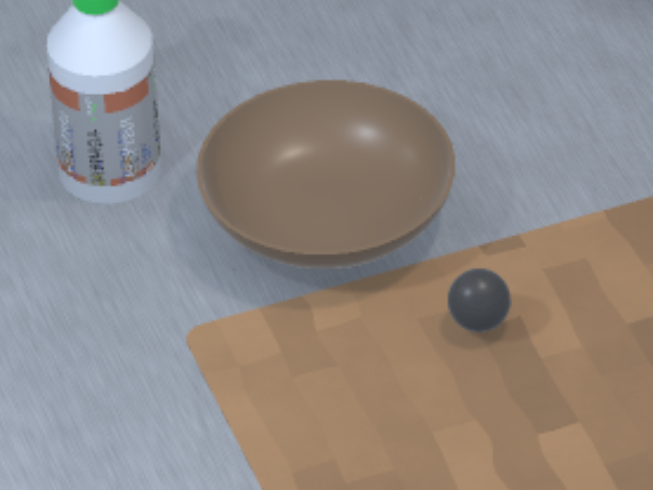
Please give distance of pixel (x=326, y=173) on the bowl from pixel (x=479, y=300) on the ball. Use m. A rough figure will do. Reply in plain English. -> I get 0.2 m.
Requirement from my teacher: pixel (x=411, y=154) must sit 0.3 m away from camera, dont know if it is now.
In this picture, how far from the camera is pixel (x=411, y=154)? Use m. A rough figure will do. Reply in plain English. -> Around 3.3 m.
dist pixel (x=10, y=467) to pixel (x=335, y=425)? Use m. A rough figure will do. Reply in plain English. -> Roughly 0.2 m in a straight line.
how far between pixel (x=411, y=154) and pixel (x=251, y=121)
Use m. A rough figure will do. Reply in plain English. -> Around 0.1 m.
